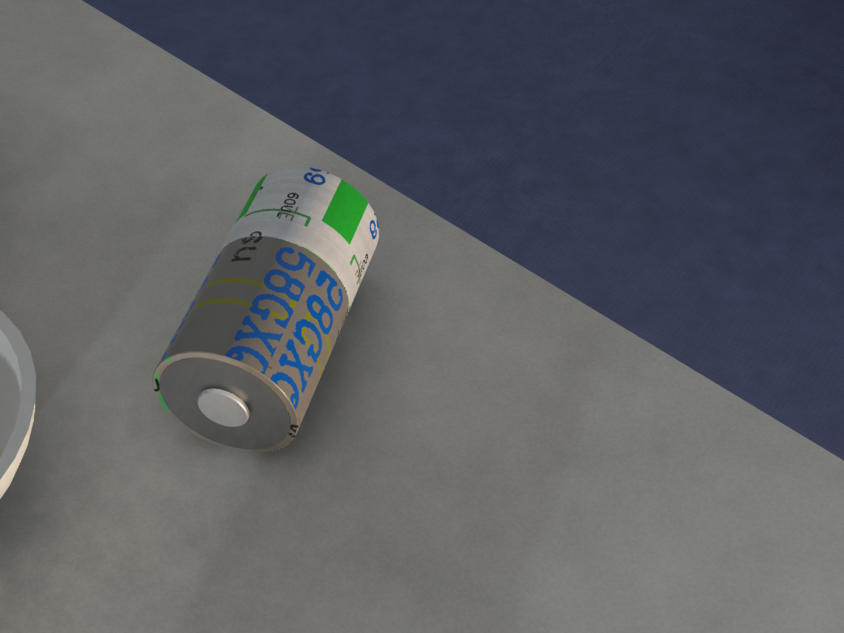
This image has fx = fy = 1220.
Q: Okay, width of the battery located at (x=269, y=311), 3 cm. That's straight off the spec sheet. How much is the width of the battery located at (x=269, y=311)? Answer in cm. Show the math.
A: Physical size ≈ 3.0 cm (given)
No estimate is needed, so the answer is 3.0 cm.
